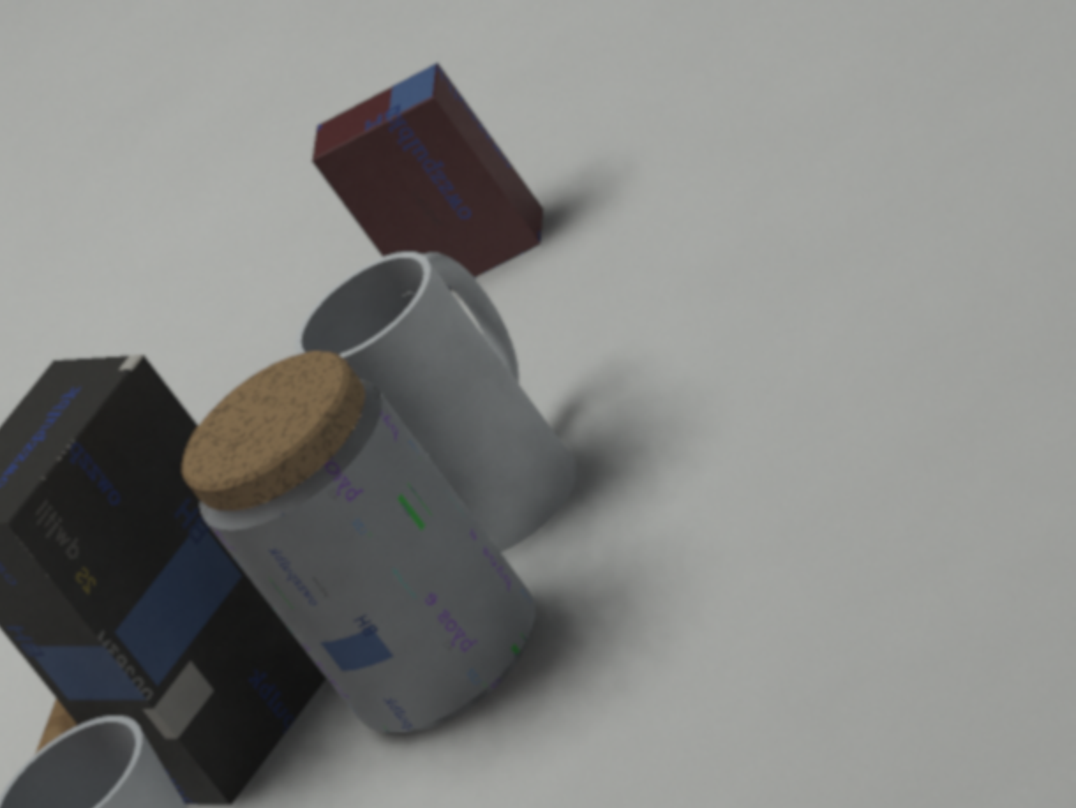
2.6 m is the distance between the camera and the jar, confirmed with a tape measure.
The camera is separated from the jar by 2.6 m.
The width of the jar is 0.1 m.
